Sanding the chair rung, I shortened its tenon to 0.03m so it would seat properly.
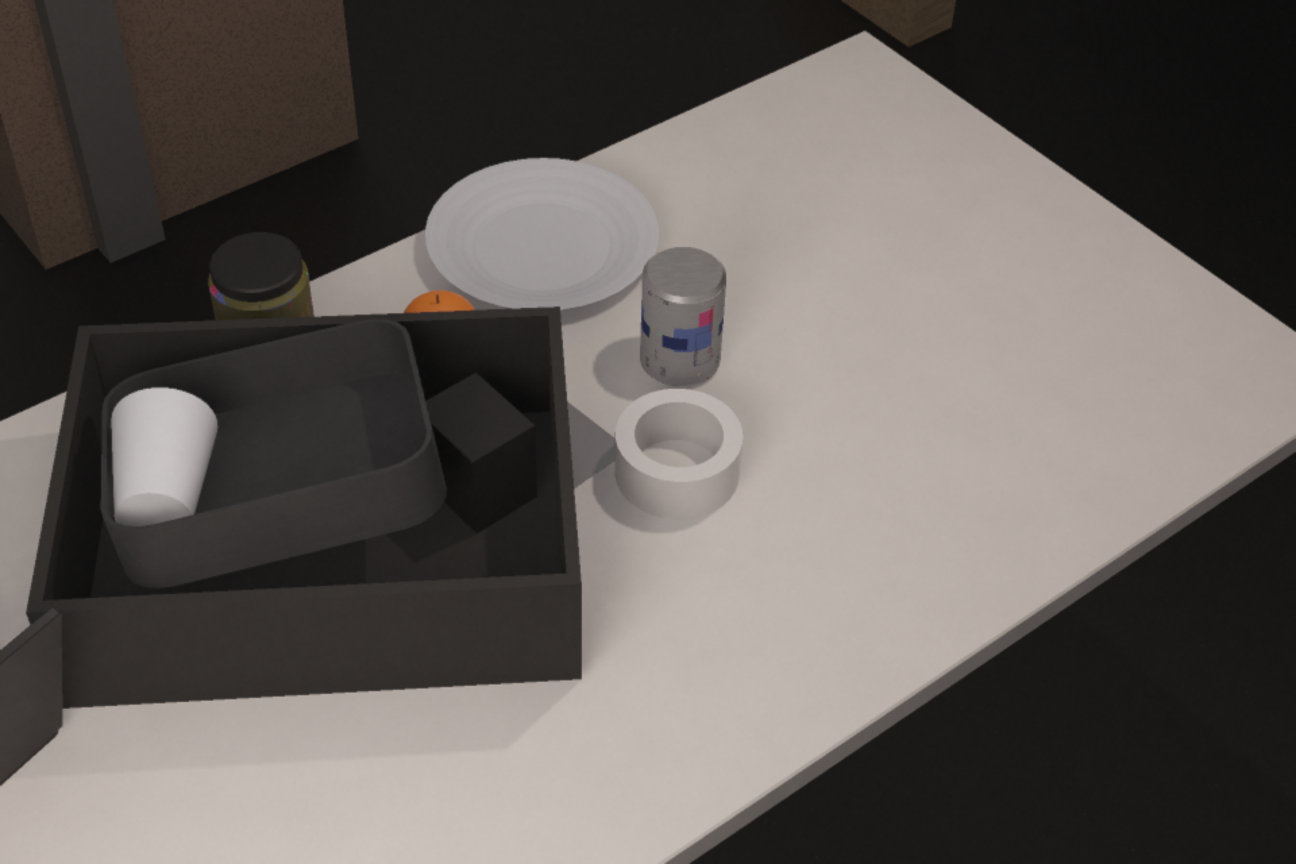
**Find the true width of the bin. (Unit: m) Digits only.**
0.26

